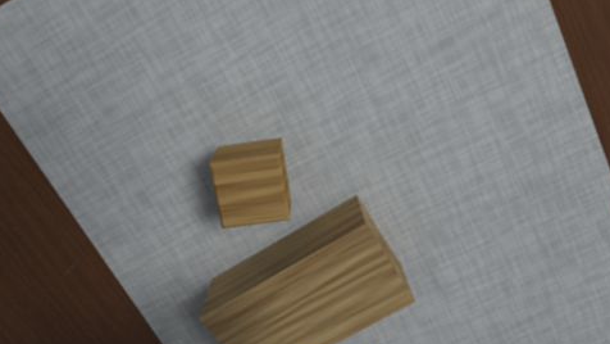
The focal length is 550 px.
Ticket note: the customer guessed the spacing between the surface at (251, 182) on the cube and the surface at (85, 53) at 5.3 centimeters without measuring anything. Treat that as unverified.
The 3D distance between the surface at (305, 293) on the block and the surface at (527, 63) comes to 13.6 centimeters.
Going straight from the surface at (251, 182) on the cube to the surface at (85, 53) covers 9.1 centimeters.
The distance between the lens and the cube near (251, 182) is 22.1 centimeters.
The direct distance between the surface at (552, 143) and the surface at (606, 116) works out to 2.5 centimeters.
